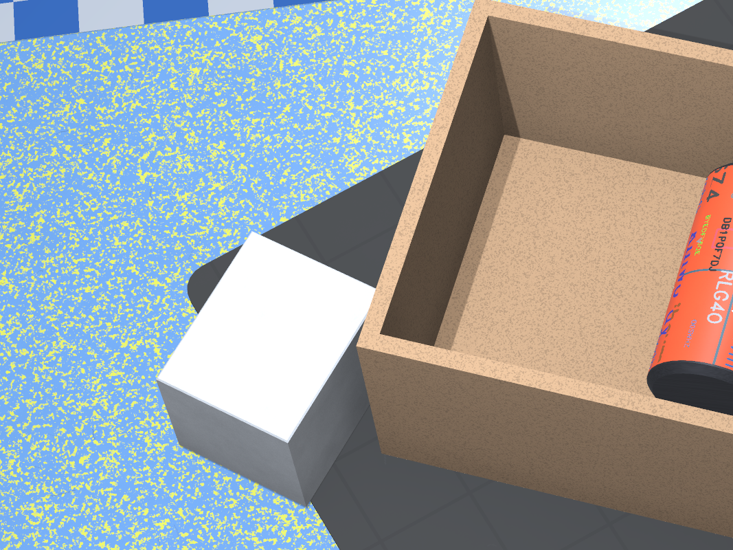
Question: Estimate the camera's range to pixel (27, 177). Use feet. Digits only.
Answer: 6

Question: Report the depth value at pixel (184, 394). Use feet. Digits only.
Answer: 5.5

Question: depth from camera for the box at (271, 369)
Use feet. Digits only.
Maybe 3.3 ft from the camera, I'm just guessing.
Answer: 5.5

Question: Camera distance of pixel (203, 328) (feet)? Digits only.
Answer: 5.5

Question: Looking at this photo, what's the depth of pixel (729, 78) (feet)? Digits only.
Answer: 5.5

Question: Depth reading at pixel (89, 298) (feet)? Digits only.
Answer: 5.9

